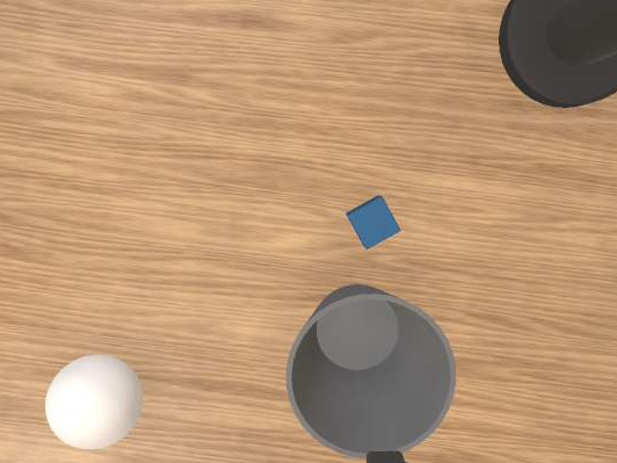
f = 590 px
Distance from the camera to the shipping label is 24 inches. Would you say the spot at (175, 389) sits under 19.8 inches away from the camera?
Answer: yes
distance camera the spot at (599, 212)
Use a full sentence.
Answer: Along the camera's viewing axis, the spot at (599, 212) is 15.6 inches out.
